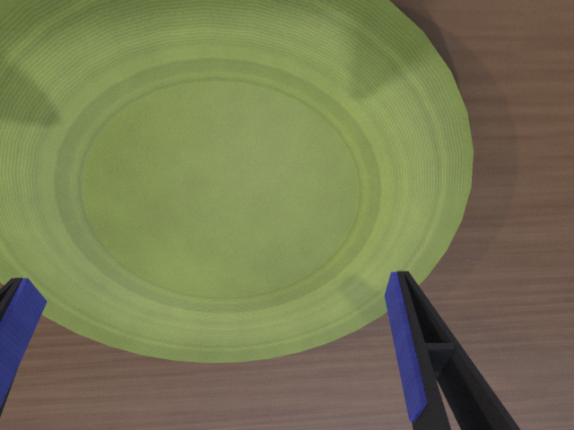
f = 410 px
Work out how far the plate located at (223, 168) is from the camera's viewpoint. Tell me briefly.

Around 16.4cm.

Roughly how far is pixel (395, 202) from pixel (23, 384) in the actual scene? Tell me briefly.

Estimated: 25.1cm.

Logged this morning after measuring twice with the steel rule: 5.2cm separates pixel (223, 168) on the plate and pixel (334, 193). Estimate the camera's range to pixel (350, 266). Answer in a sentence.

The depth is 21.9cm.

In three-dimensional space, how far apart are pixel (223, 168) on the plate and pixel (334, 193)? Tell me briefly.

Using the given value, 5.2cm.

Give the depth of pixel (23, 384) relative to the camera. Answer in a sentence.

That's 27.9cm.

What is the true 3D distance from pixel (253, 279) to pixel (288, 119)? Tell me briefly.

9.6cm

